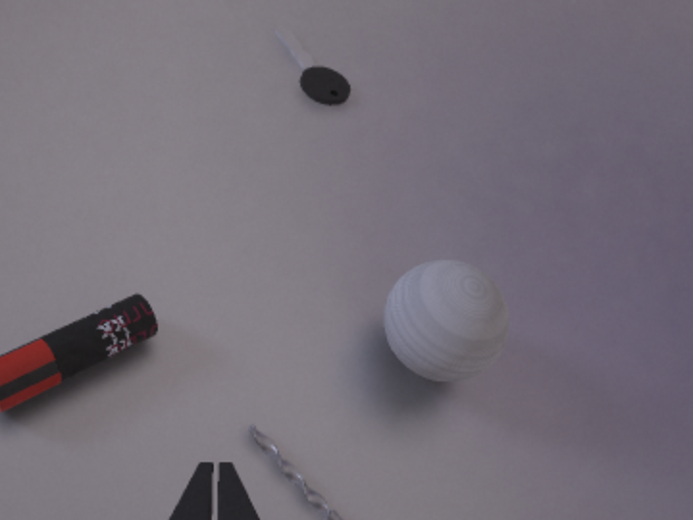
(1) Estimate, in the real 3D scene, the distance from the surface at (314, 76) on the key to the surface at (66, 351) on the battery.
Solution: Roughly 7.2in
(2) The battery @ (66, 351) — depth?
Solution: Roughly 7.3in
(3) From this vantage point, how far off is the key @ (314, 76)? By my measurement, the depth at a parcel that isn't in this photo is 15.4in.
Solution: Roughly 12.5in
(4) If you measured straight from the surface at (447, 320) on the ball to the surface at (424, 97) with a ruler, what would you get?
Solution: Roughly 6.4in
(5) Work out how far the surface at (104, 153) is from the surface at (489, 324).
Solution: Roughly 5.9in
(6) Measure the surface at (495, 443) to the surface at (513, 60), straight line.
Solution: Roughly 9.2in
